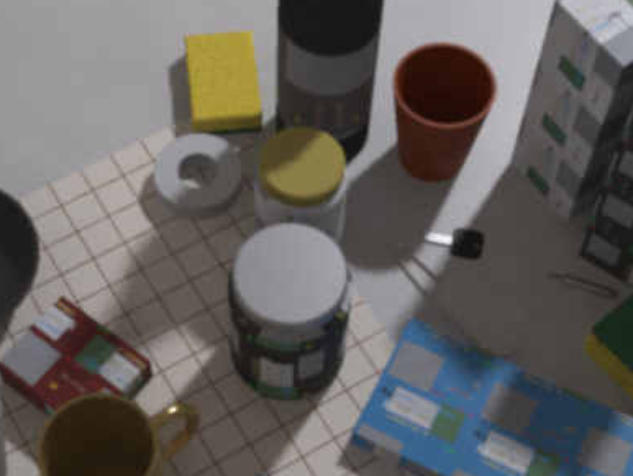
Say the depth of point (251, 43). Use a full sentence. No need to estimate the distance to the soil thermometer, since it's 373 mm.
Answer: The scene depth at point (251, 43) is 1180 mm.
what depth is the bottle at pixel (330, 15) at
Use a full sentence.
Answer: Measured from the camera, the bottle at pixel (330, 15) is 985 mm away.
